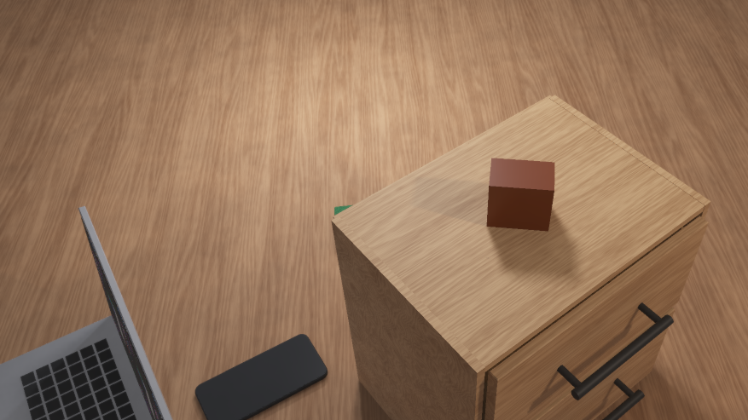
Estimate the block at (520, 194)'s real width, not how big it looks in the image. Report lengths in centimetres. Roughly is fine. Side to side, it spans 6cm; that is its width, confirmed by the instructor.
6cm
